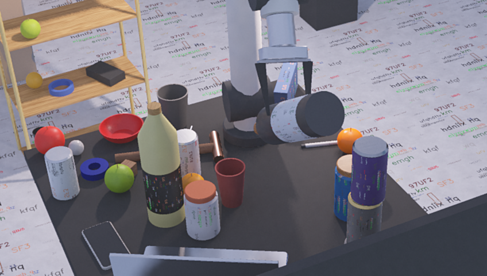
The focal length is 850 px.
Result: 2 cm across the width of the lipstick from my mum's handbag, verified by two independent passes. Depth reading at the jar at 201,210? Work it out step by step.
Real span ≈ 13.6 cm
Edge pixels: (199, 180), (204, 239)
Span in the image = √((204 − 199)² + (239 − 180)²) = 59 px
Depth = focal length × real span ÷ span in the image = 850 × 13.6 ÷ 59 = 195.9 cm
